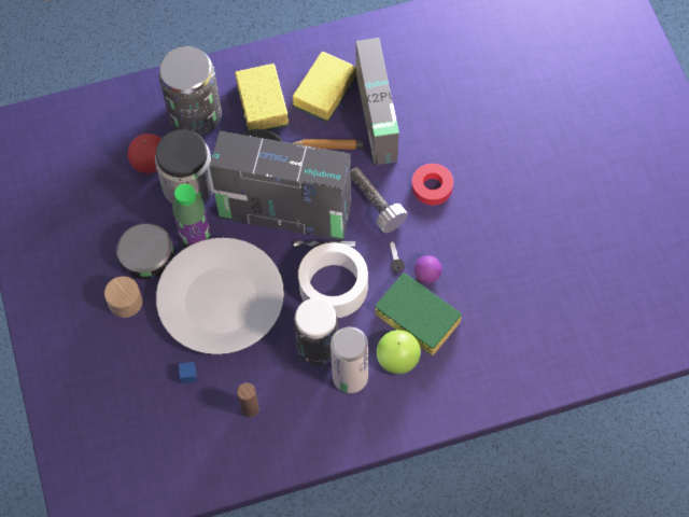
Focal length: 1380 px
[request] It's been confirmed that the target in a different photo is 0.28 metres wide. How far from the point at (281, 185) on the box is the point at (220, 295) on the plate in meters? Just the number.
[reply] 0.21
